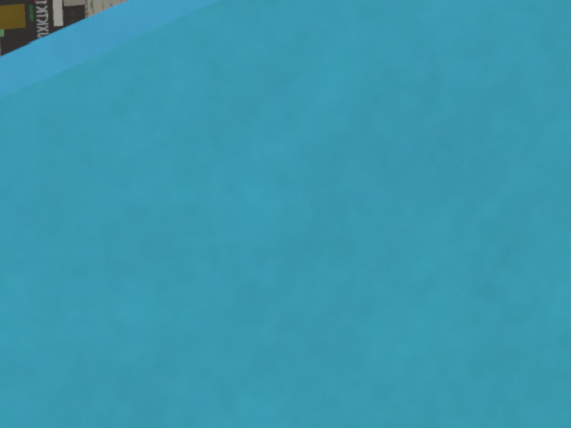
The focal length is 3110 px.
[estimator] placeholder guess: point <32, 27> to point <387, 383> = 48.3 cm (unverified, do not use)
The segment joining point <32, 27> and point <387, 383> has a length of 60.2 cm.
